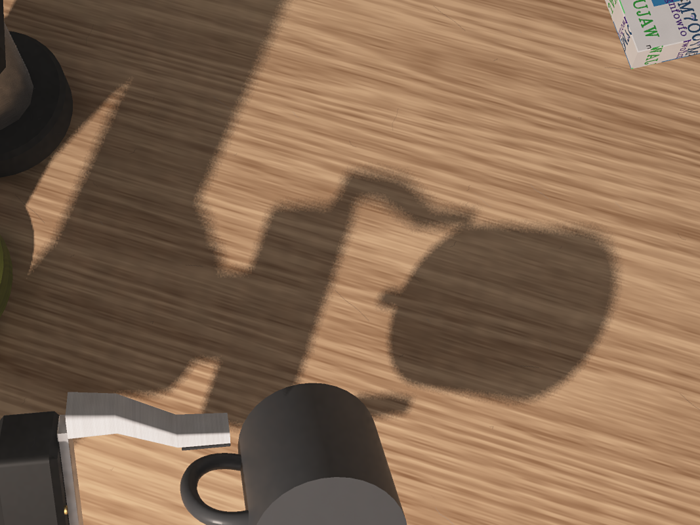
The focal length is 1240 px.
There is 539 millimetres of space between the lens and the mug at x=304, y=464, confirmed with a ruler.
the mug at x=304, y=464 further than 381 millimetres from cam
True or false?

true

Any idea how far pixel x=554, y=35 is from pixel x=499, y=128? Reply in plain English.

I get 82 millimetres.

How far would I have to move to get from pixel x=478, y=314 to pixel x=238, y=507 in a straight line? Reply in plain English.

I get 189 millimetres.

